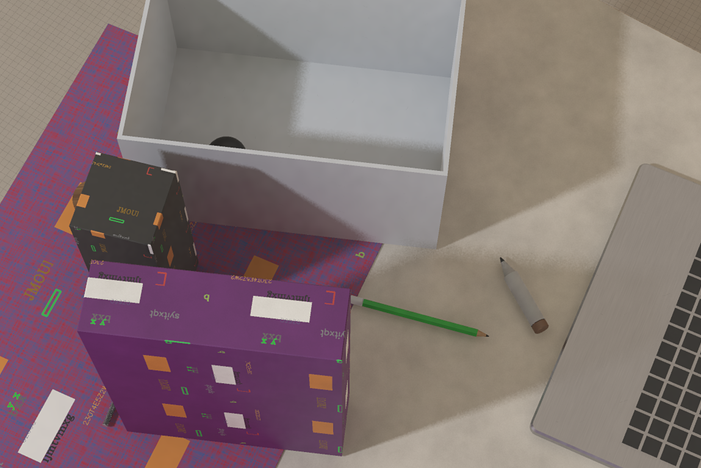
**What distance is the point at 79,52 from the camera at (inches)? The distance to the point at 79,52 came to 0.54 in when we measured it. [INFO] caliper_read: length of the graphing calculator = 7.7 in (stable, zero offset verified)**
It looks closer to 99.6 in, so I'd double-check that 0.54 in.

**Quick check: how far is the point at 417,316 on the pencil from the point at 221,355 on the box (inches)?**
13.1 in

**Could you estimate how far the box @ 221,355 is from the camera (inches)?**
44.6 in

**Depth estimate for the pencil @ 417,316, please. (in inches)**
55.9 in

